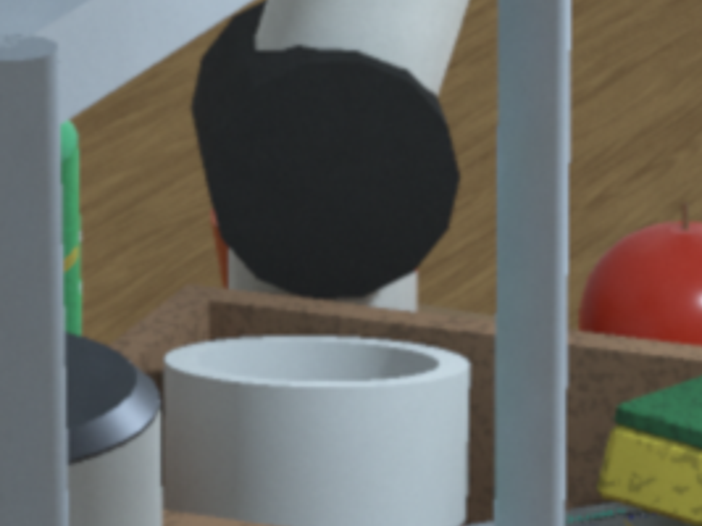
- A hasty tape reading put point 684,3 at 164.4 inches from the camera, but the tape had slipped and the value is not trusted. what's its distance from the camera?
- 194.9 inches
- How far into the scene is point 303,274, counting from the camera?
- 62.5 inches
